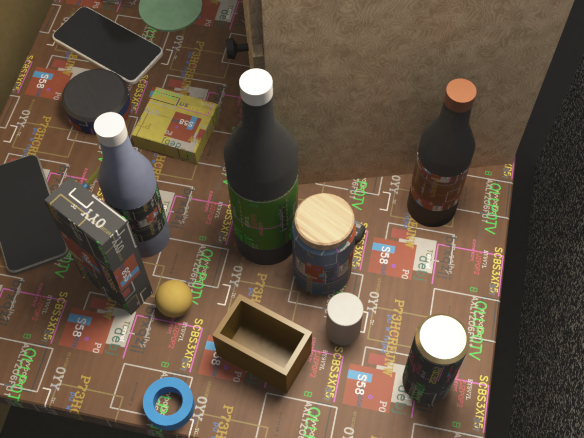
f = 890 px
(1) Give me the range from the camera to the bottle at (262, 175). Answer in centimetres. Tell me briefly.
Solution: The camera is 88.3 cm from the bottle at (262, 175).
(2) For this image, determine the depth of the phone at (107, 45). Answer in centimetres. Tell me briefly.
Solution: It's roughly 120.6 cm from the lens.
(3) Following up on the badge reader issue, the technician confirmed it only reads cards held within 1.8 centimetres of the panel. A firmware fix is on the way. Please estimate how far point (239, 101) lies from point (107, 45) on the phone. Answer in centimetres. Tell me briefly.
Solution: approx 20.3 cm
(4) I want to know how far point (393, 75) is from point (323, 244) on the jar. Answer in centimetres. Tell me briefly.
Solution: That's roughly 19.2 cm.
